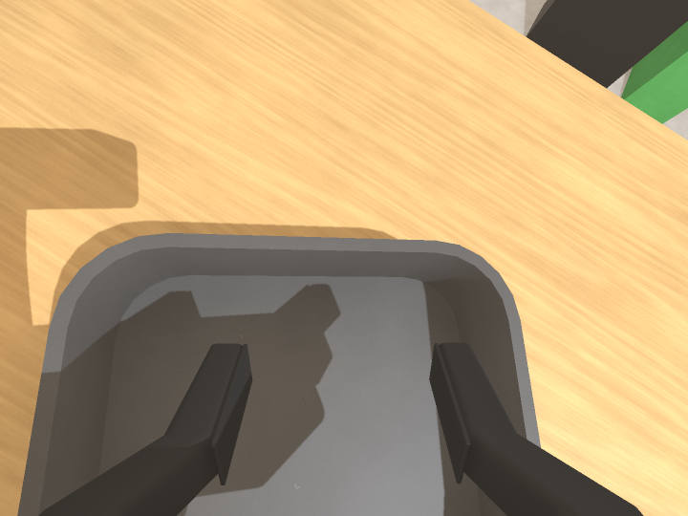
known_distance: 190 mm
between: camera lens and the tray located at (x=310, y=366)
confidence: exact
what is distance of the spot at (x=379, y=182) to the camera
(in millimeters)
Approx. 230 mm.
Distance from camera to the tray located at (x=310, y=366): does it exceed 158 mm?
Yes.
